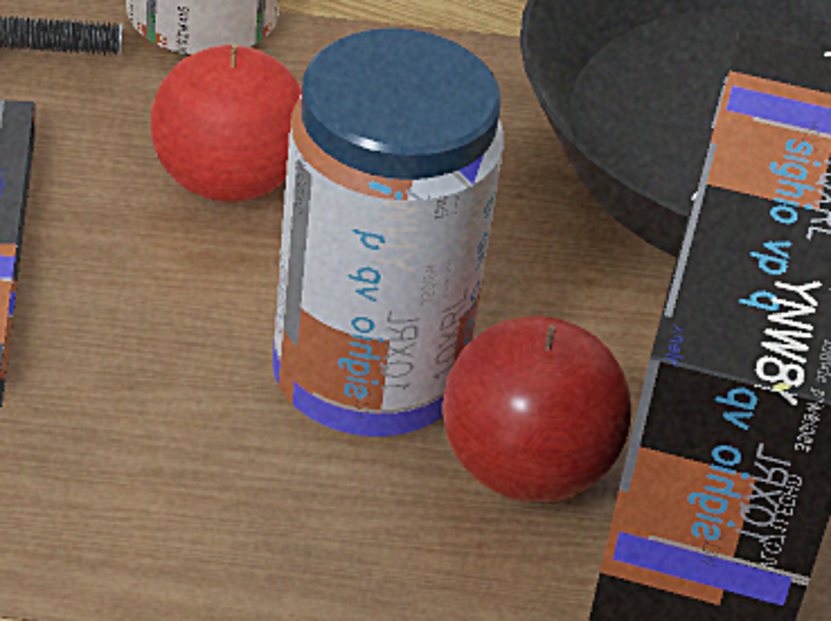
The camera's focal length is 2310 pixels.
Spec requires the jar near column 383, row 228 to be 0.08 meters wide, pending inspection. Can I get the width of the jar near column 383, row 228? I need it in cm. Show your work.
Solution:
Distance from the camera ≈ 82.6 cm
Edge pixels: (285, 216), (485, 247)
Size in pixels = √((485 − 285)² + (247 − 216)²) = 202 px
Real size = distance from the camera × size in pixels ÷ focal length = 82.6 × 202 ÷ 2310 = 7.2 cm
